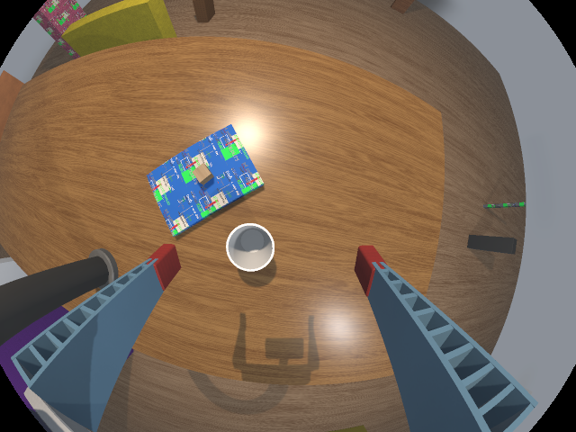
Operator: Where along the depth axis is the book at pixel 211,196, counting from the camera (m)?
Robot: Roughly 0.32 meters
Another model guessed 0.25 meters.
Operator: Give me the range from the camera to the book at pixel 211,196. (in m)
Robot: Roughly 0.32 meters
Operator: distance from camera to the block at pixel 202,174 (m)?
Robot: Roughly 0.3 meters
